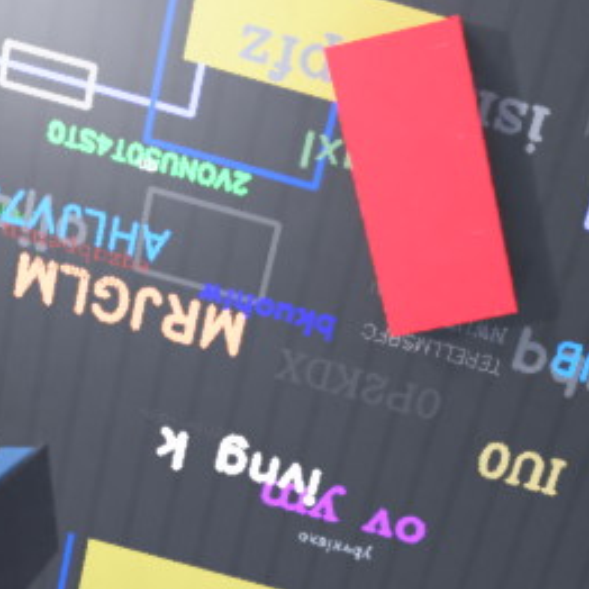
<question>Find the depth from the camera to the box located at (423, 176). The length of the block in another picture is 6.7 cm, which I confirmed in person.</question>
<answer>31.3 cm</answer>
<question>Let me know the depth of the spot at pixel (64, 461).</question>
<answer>40.4 cm</answer>
